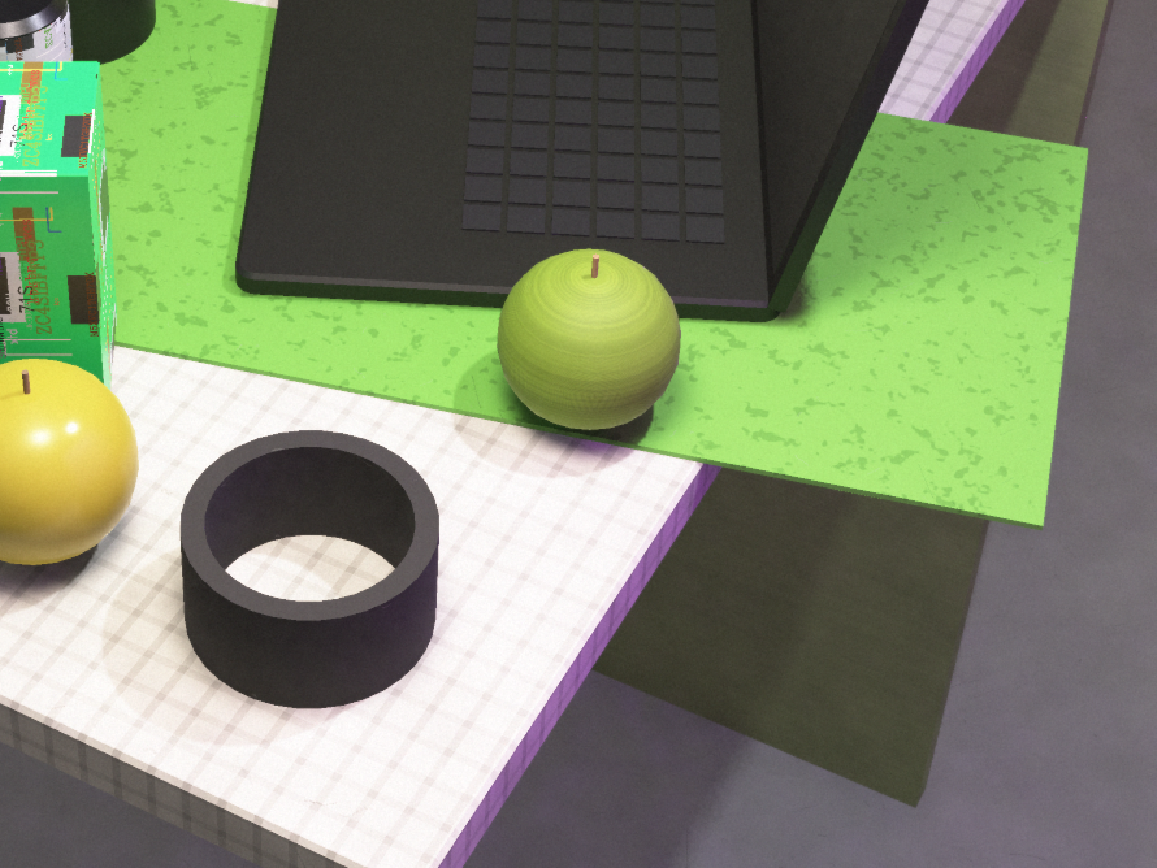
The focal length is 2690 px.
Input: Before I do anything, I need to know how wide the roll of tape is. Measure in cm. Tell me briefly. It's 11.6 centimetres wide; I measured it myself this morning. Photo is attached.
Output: You said it's 11.6 centimetres.
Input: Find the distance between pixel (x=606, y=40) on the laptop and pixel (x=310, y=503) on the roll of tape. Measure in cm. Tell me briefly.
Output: Straight line: 41.7 centimetres.
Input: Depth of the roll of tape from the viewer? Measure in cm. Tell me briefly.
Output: The camera is 130.4 centimetres from the roll of tape.
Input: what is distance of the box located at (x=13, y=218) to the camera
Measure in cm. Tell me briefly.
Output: The depth is 127.2 centimetres.
